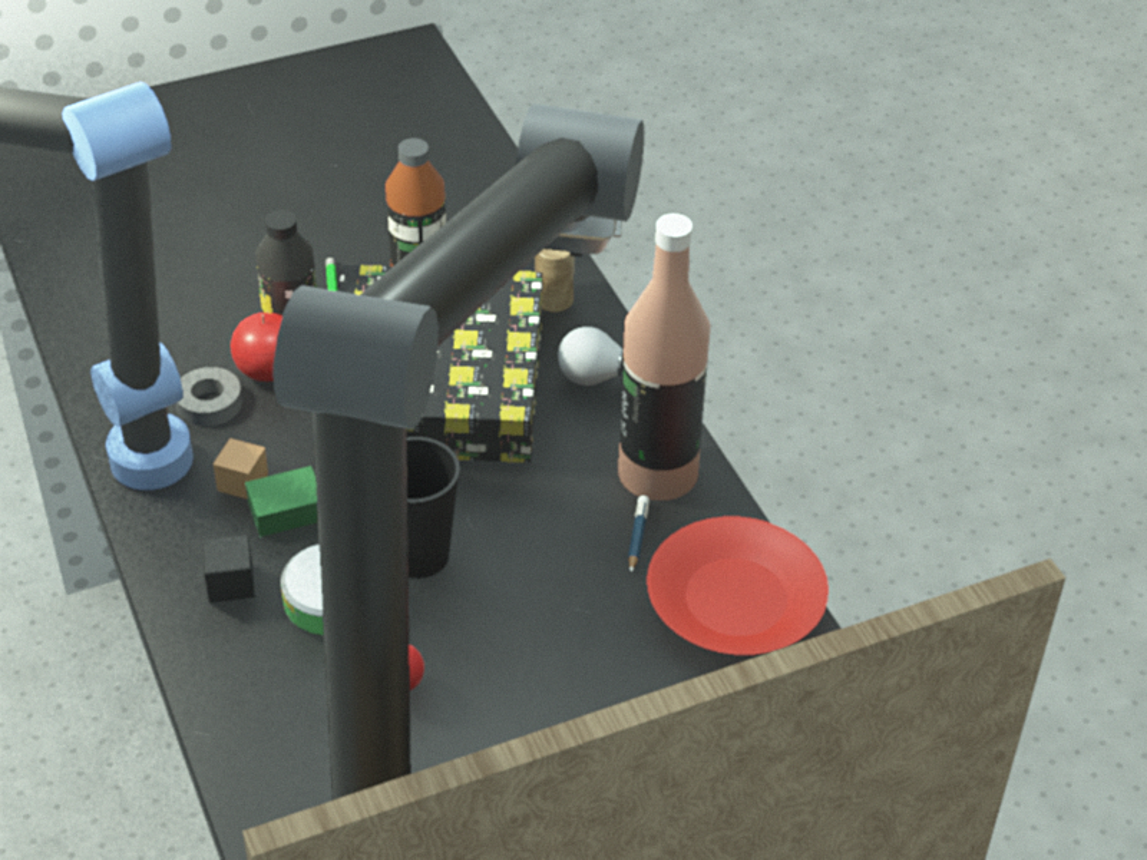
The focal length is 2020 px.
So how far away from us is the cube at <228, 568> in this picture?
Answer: 1.77 metres
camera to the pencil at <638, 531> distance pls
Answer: 1.86 metres
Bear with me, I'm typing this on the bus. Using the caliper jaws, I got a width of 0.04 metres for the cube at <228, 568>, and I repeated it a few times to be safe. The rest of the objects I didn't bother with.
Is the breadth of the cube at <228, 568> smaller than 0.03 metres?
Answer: no
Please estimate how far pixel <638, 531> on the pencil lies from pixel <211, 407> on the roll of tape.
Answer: 0.41 metres
